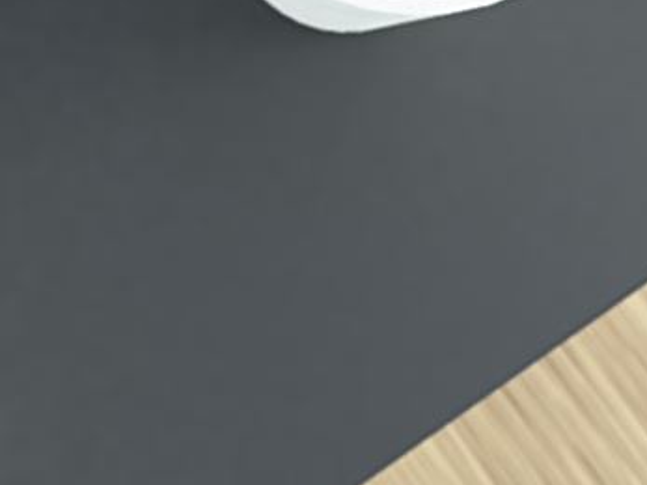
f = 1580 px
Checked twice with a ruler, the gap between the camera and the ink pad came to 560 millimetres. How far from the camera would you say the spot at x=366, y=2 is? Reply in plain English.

About 269 millimetres.

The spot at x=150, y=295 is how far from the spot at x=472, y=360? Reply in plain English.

That's roughly 77 millimetres.

